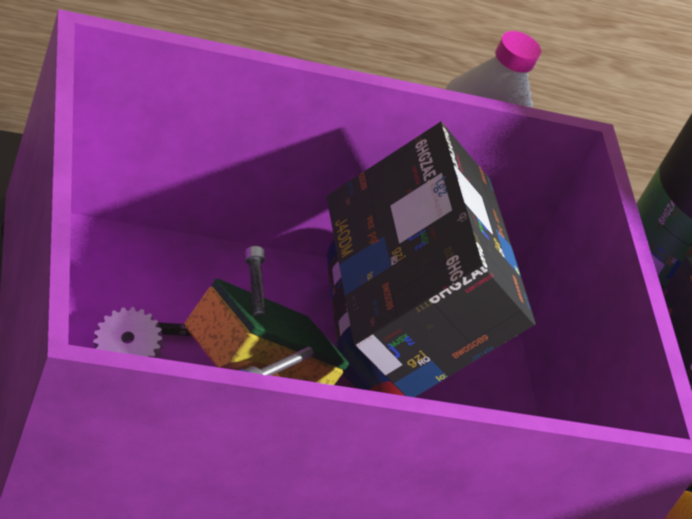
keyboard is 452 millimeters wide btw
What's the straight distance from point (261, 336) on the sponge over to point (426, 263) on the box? The segment joining point (261, 336) on the sponge and point (426, 263) on the box has a length of 117 millimeters.
